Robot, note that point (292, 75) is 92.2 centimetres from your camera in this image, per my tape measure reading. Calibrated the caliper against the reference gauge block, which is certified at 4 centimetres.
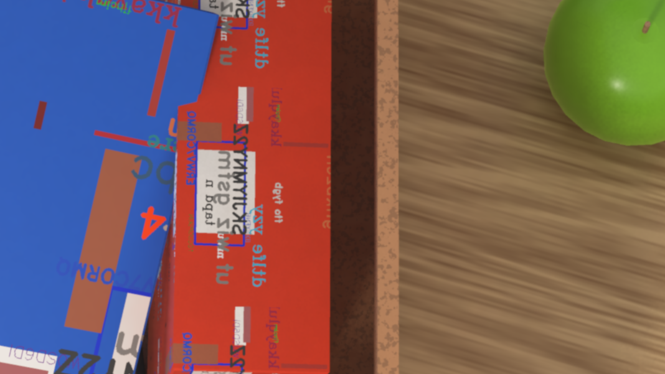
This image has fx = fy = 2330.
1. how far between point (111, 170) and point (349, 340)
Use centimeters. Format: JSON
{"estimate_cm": 18.9}
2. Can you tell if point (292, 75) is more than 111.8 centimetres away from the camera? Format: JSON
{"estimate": false}
